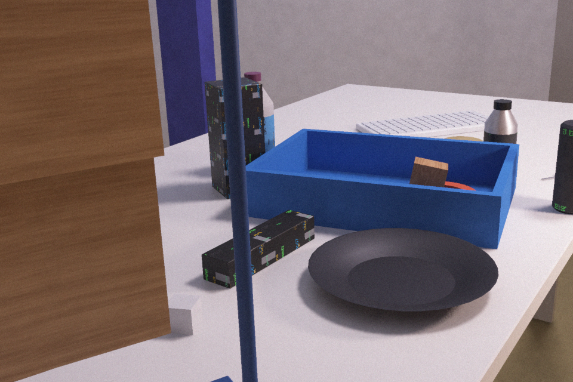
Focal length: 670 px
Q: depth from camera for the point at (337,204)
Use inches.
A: Depth: 37.9 inches.
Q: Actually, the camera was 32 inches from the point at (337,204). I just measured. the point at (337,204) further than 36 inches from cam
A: Nope.
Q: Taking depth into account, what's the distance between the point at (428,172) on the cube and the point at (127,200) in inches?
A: I get 20.4 inches.
